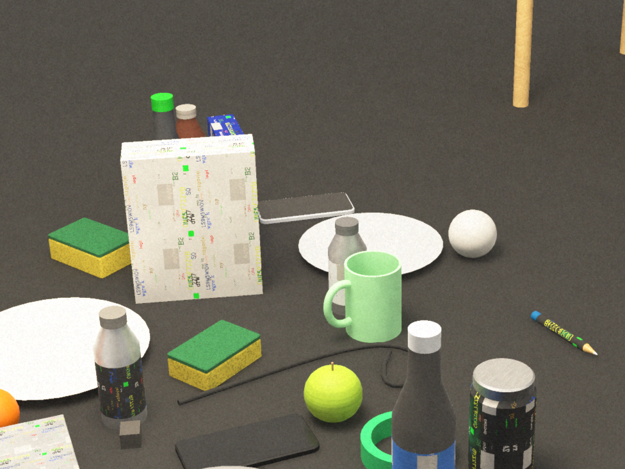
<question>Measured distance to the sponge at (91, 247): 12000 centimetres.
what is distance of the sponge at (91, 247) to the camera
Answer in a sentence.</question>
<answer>It looks closer to 174 centimetres, so I'd double-check that 12000 centimetres.</answer>
